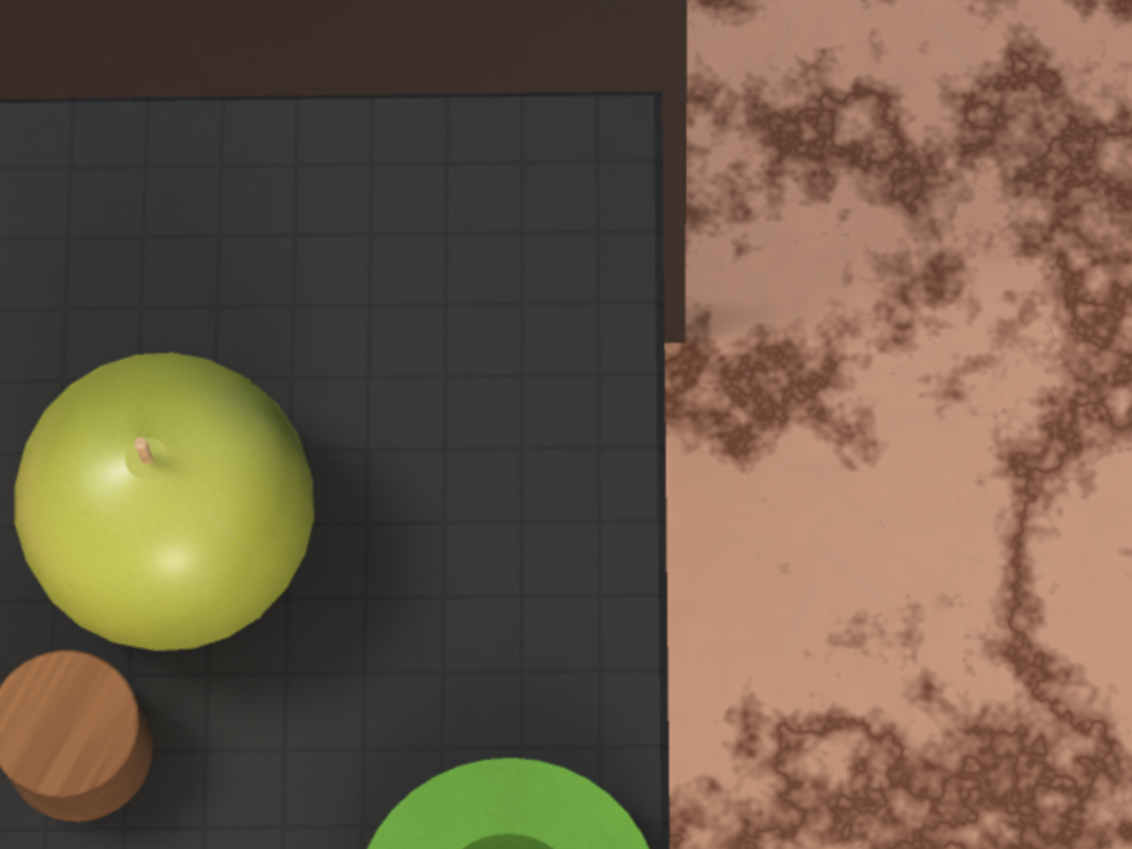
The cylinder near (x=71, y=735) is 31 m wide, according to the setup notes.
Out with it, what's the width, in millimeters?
About 31 millimeters, going by the photo. Is 31 m a typo?
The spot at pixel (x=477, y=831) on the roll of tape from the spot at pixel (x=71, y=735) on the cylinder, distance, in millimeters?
Around 89 millimeters
